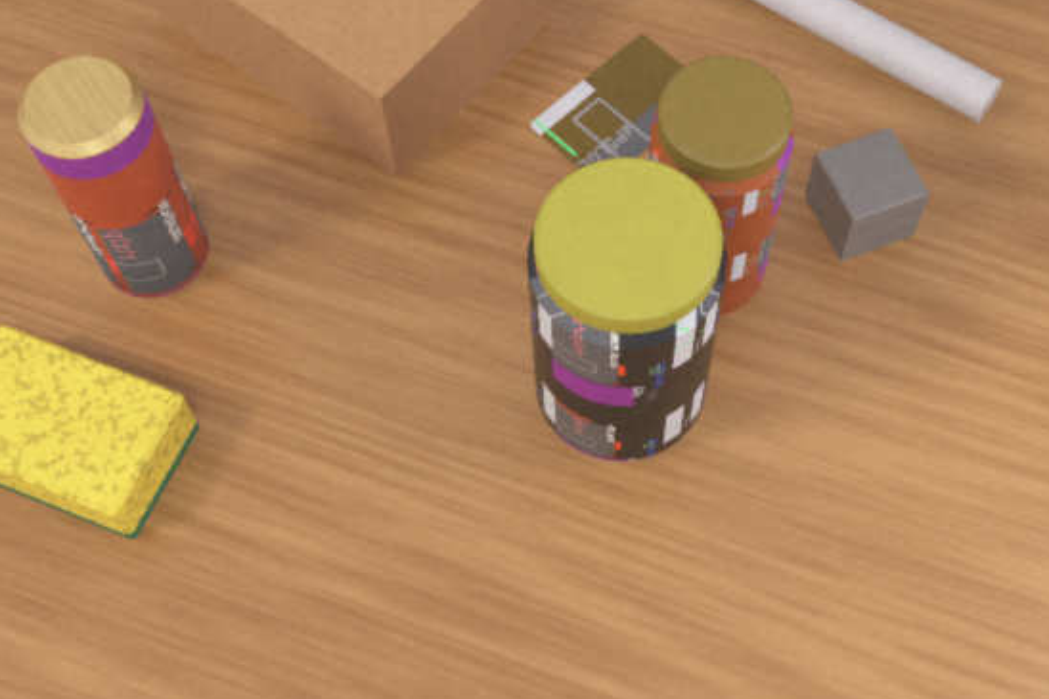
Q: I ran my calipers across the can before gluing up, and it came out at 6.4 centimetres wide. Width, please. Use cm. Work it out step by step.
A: Real size ≈ 6.4 cm (as stated)
Answer: 6.4 cm
